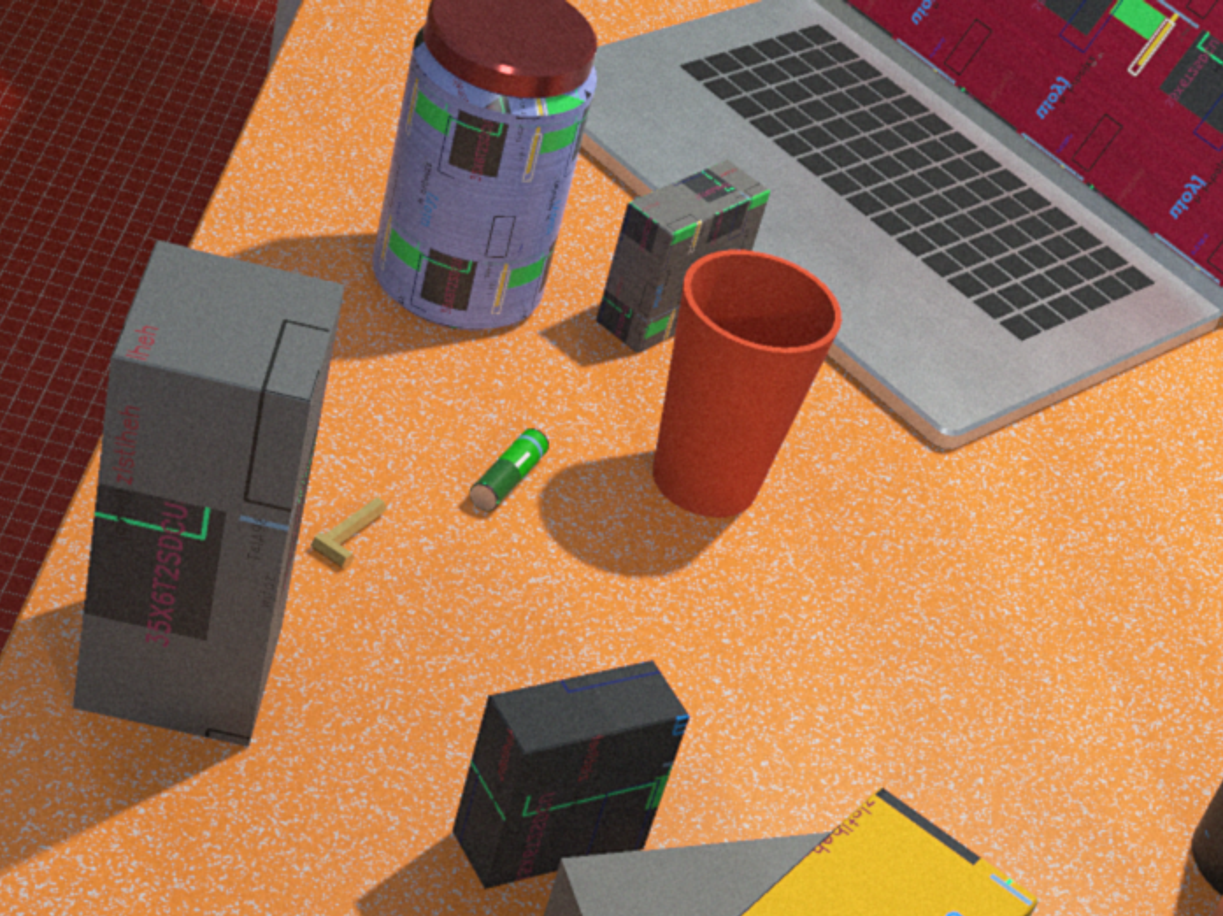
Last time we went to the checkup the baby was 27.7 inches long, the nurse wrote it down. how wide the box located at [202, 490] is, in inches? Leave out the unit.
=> 2.9
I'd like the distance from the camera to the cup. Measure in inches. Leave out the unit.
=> 43.2
